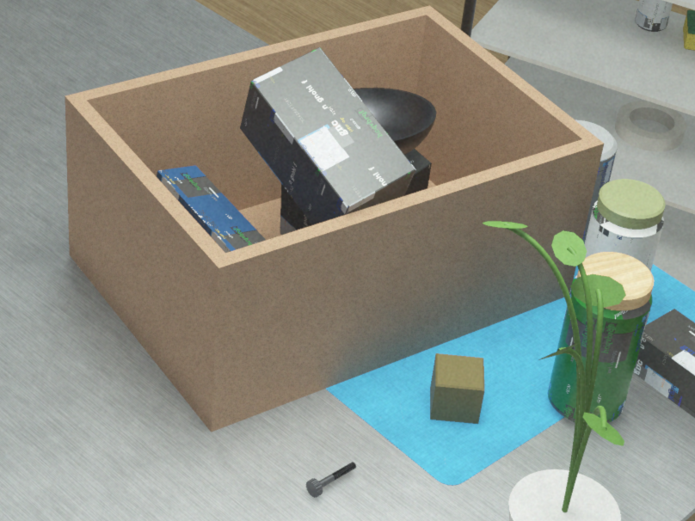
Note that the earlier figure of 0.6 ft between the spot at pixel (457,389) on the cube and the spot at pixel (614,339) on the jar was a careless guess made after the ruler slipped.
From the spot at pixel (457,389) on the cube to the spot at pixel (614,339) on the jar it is 0.4 ft.
